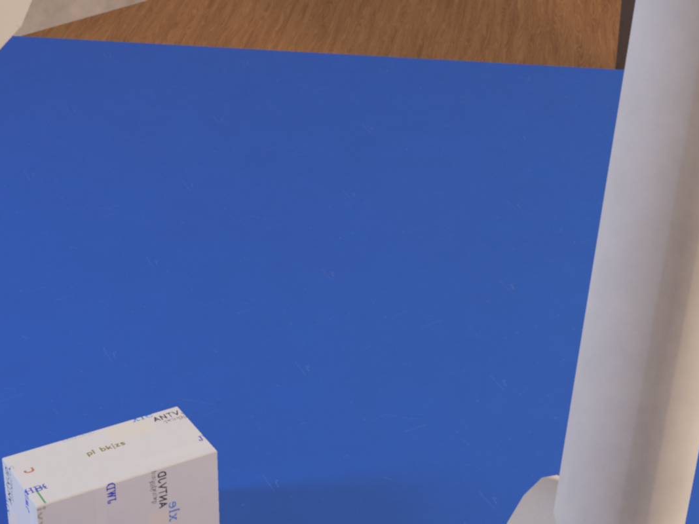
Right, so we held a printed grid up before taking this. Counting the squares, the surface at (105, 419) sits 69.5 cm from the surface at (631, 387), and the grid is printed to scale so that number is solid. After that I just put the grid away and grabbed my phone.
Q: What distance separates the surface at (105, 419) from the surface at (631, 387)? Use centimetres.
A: 69.5
